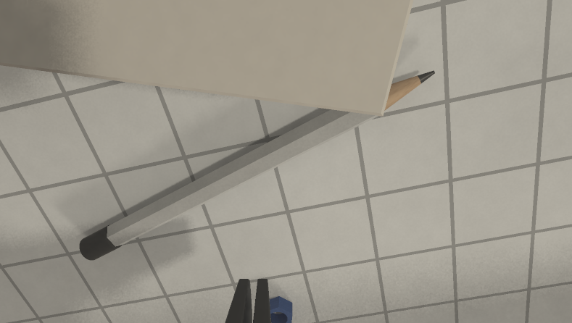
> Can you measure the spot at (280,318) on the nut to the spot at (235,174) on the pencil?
In the real scene, the spot at (280,318) on the nut and the spot at (235,174) on the pencil are separated by 81mm, point to point.
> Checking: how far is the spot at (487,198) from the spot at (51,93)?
Measured point to point, the spot at (487,198) and the spot at (51,93) are 168mm apart.
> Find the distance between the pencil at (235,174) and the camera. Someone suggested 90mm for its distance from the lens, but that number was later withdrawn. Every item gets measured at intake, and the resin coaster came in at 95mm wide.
In camera coordinates, the pencil at (235,174) has a depth of 134mm.
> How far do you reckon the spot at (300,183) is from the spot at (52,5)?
A string stretched from the spot at (300,183) to the spot at (52,5) would measure 100mm.
